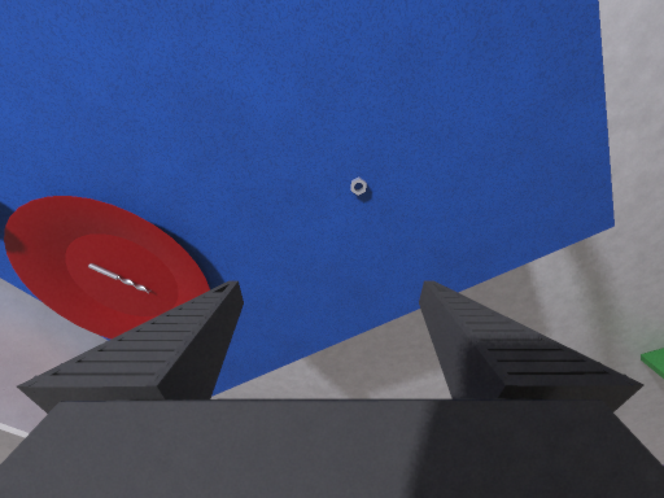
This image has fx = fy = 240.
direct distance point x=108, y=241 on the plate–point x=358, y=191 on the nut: 326 millimetres.
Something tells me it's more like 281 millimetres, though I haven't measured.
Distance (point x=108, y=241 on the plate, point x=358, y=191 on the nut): 326 millimetres.
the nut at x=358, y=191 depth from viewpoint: 265 millimetres.
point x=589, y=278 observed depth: 1250 millimetres.
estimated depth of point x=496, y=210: 282 millimetres.
